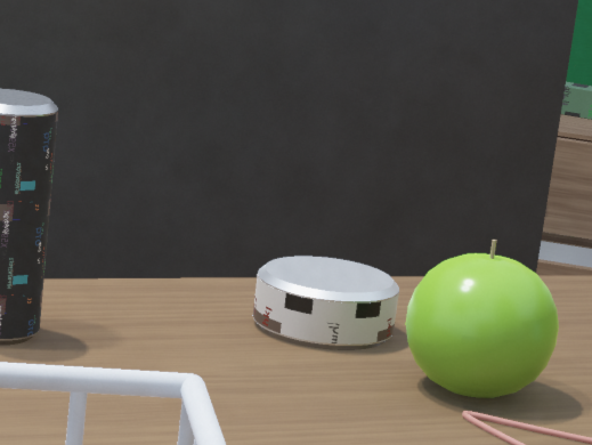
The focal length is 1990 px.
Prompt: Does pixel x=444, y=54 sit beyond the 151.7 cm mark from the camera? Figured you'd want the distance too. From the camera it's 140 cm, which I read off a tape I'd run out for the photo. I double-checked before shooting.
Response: no

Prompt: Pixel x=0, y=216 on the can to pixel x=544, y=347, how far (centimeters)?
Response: approximately 24.6 cm

